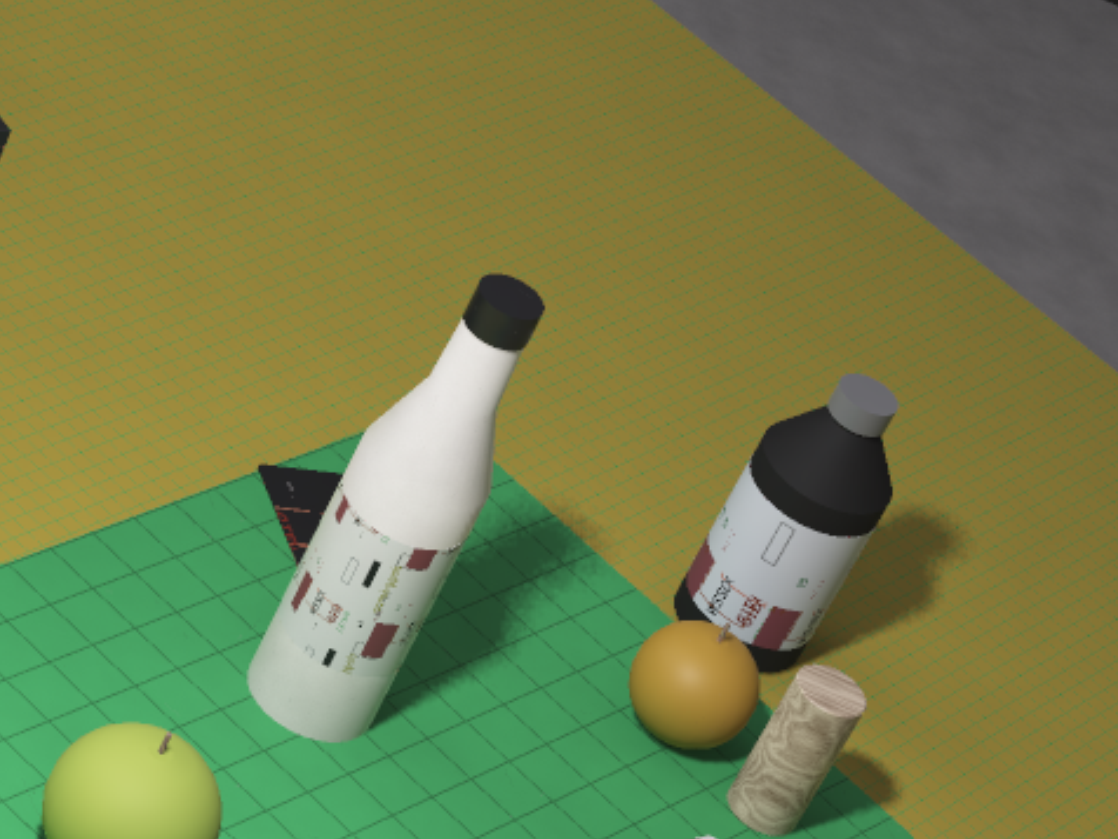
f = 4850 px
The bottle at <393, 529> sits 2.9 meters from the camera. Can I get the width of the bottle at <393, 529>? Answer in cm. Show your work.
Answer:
Depth ≈ 290.0 cm, as given
Edge pixels: (343, 474), (465, 535)
Apparent size = √((465 - 343)² + (535 - 474)²) = 136 px
Physical size = depth · apparent size / focal length = 290.0 · 136 / 4850 = 8.1 cm
